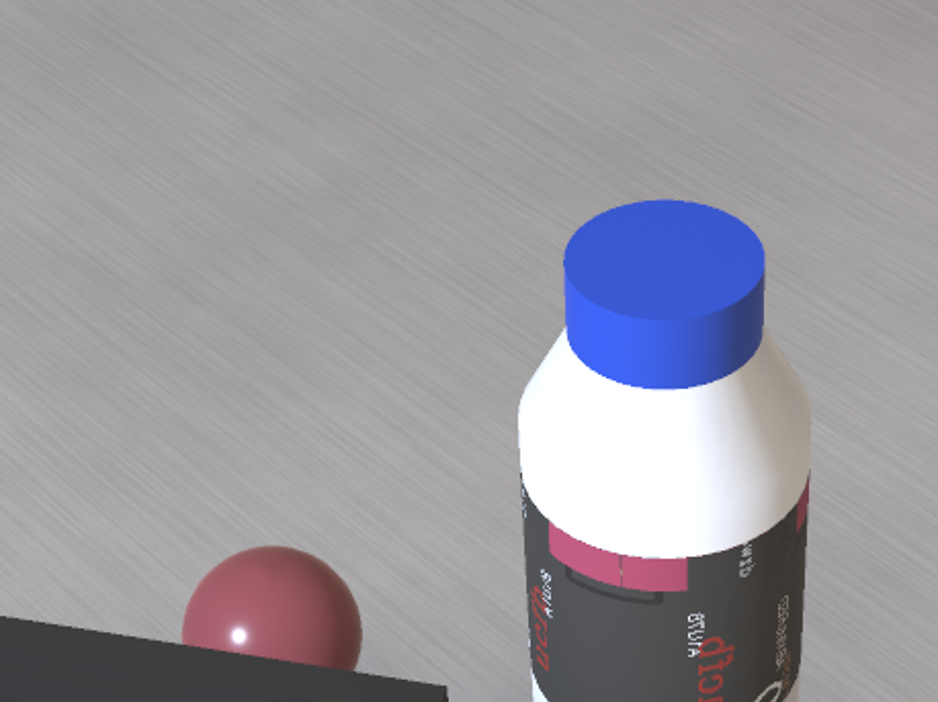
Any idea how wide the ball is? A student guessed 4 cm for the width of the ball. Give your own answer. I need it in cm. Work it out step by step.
Depth: about 42.8 cm
Edge pixels: (196, 589), (358, 615)
Span in pixels = sqrt((358 - 196)^2 + (615 - 589)^2) = 164 px
Focal length: about 2540 px
Real span = depth * span in pixels / focal length = 42.8 * 164 / 2540 = 2.8 cm
